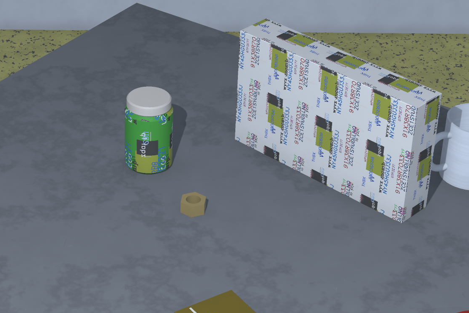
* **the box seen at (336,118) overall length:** 0.3 m
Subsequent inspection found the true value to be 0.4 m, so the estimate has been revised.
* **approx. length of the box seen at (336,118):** 0.4 m
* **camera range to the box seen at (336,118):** 2.4 m
